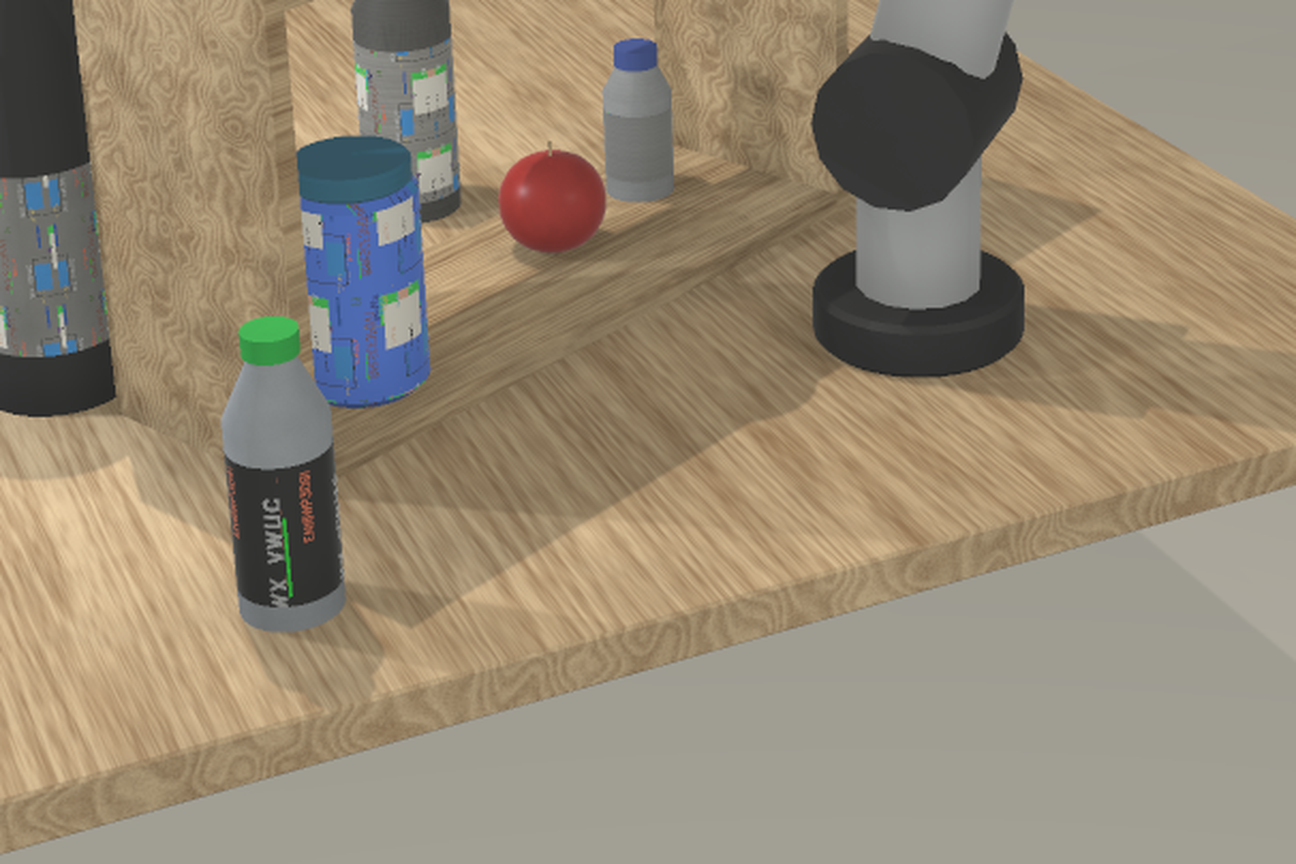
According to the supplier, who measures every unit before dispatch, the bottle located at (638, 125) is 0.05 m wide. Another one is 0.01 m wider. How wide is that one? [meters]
0.06 m
